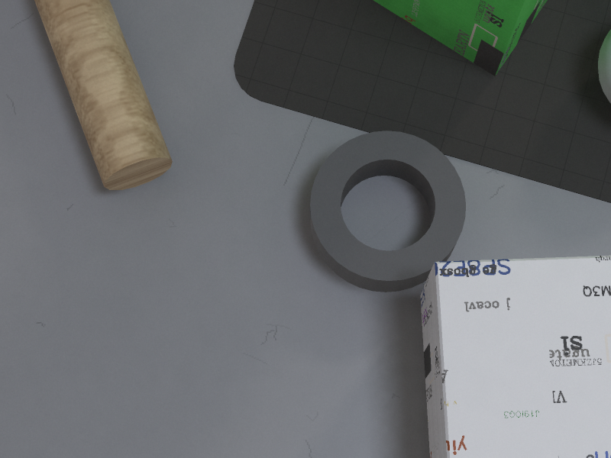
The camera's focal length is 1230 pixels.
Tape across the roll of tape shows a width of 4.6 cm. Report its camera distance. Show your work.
Physical span: about 4.6 cm (given)
Edge pixels: (310, 211), (465, 211)
Span in the image = 465 - 310 = 155 px
Distance = focal length * physical span / span in the image = 1230 * 4.6 / 155 = 36.5 cm
